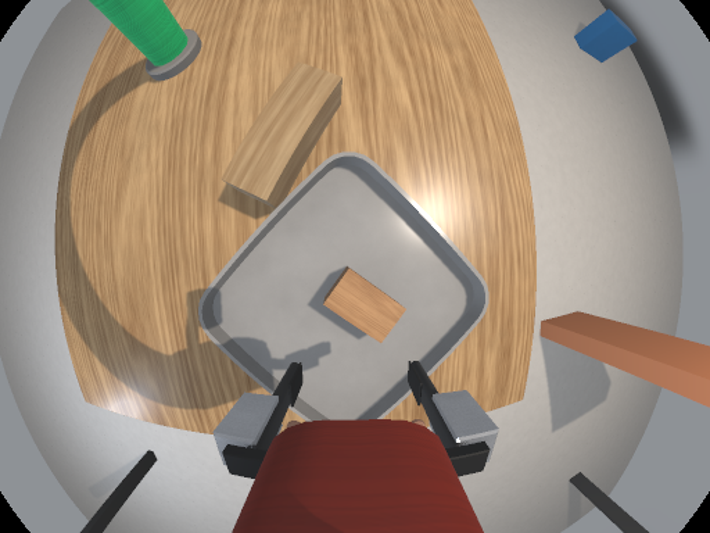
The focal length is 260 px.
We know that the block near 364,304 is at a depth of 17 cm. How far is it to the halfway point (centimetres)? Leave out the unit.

8.5

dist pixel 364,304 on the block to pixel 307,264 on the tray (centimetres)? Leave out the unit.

5.6

